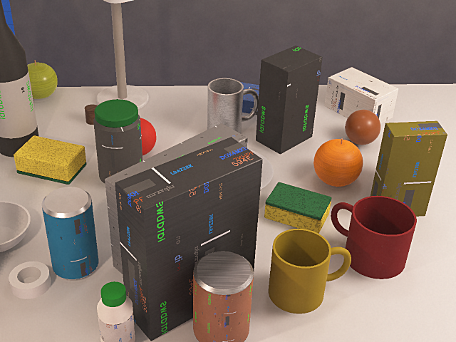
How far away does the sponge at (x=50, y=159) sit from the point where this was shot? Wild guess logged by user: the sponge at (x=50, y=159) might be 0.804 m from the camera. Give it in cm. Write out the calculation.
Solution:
Real size ≈ 11.7 cm
Endpoints: (16, 152), (84, 167)
Size in the image = √((84 - 16)² + (167 - 152)²) = 70 px
Focal length ≈ 640 px
Depth = focal length · real size / size in the image = 640 · 11.7 / 70 = 107.0 cm
